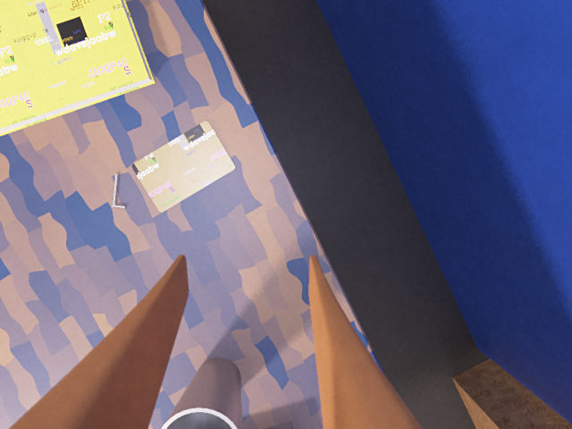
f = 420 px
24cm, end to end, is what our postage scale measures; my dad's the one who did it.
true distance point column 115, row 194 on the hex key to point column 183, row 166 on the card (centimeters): 7
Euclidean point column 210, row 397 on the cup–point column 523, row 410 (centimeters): 113.8
